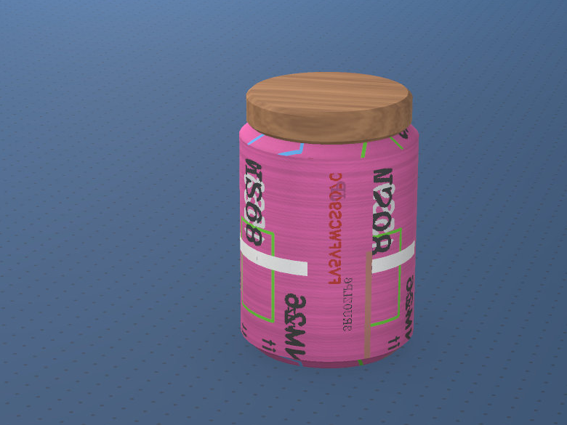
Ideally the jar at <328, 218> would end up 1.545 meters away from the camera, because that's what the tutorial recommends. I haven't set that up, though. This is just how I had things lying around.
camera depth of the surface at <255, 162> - 0.76 meters
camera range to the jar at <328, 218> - 0.751 meters
